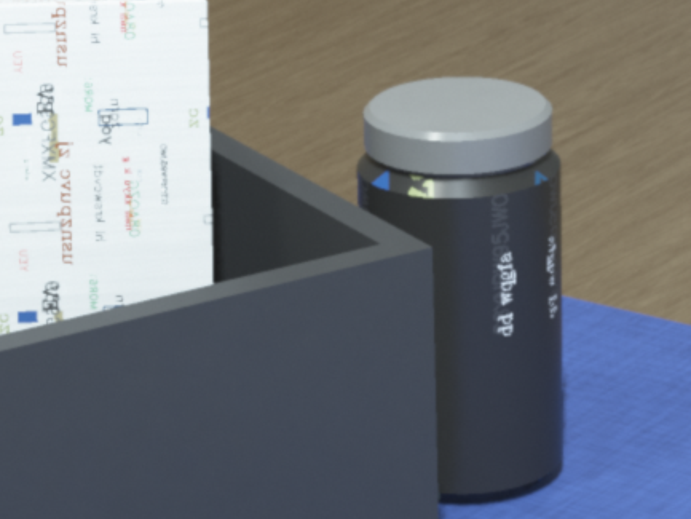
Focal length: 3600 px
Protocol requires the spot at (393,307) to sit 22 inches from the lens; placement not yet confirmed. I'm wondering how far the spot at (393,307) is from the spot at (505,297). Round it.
approximately 4 inches
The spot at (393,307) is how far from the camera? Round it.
approximately 41 inches
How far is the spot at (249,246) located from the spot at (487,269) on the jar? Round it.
approximately 3 inches
